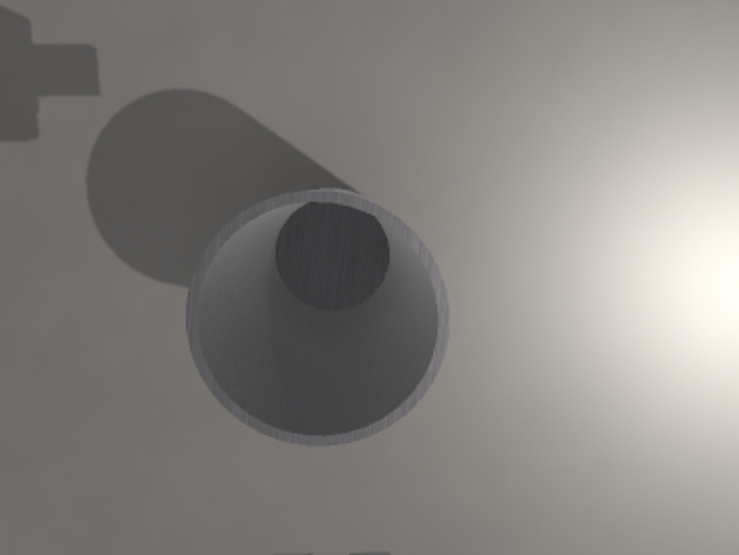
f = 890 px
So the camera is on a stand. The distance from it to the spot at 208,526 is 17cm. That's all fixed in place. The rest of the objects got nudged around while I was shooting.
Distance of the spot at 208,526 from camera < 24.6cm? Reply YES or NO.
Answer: YES
